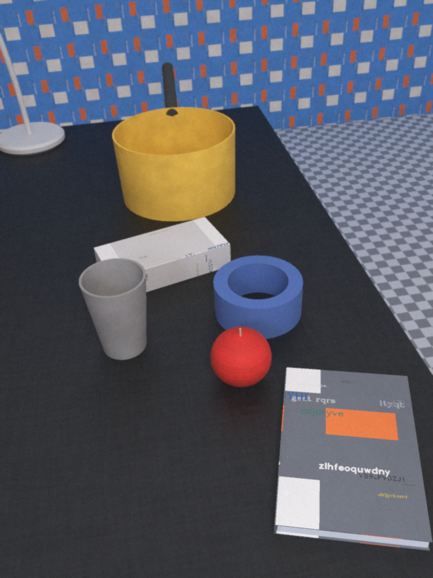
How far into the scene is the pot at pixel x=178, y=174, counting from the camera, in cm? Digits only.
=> 90.4
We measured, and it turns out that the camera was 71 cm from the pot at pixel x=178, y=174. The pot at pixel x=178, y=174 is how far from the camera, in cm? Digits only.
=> 71
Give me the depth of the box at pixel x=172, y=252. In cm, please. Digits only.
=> 63.9
